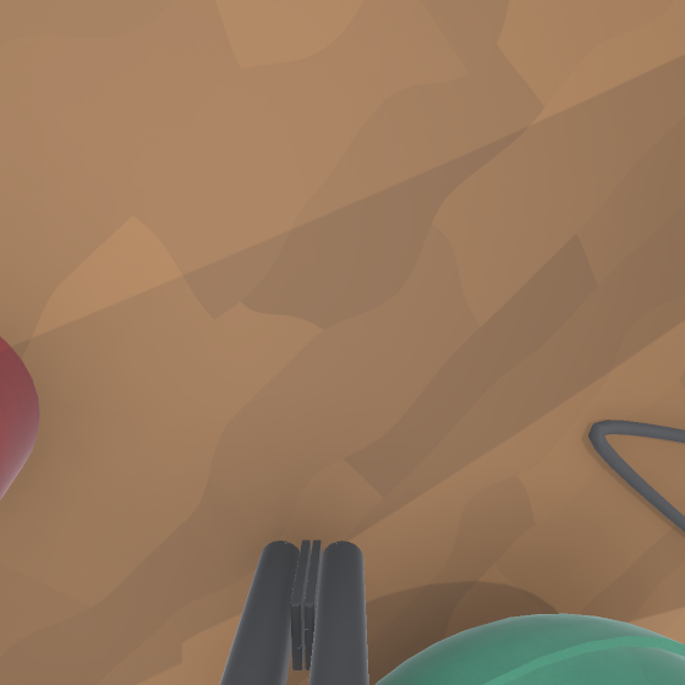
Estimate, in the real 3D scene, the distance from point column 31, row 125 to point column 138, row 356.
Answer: Just about 45 mm.
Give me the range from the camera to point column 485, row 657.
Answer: I'd estimate 103 mm.
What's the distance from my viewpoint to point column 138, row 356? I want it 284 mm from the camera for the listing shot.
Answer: Maybe 94 mm.
